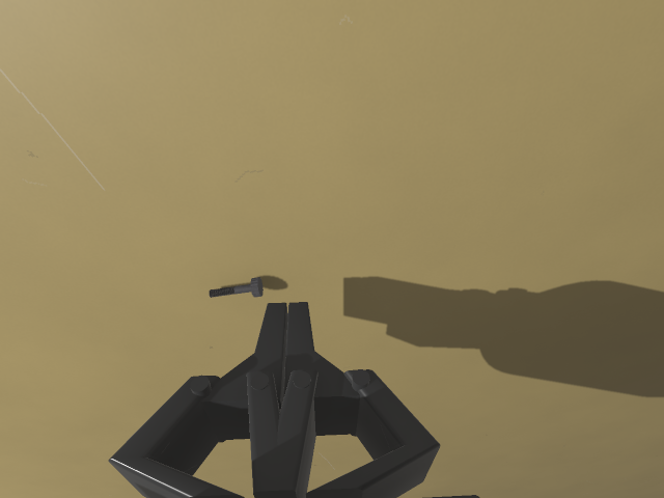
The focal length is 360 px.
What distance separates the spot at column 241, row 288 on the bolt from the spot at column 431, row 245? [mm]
71
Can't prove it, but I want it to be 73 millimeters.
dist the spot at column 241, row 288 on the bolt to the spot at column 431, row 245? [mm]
71
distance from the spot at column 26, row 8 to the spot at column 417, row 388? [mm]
208
